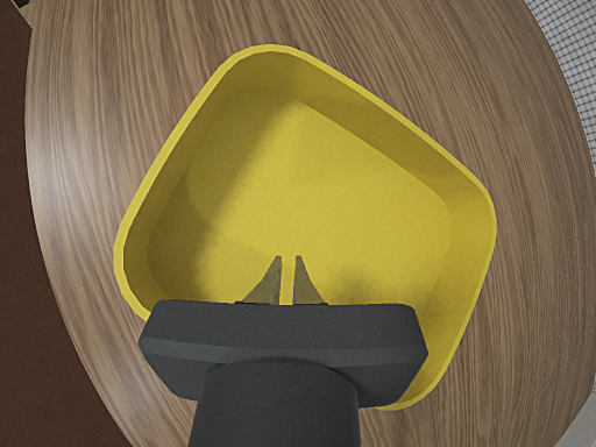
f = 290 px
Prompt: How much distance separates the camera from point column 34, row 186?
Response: Approx. 20 cm

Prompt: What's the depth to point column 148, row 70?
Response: Approx. 23.4 cm

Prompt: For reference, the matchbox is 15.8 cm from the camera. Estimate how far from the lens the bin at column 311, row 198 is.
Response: Approx. 26.6 cm

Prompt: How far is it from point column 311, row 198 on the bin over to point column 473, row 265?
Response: Approx. 18.1 cm

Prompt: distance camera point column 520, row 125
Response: Approx. 37.2 cm

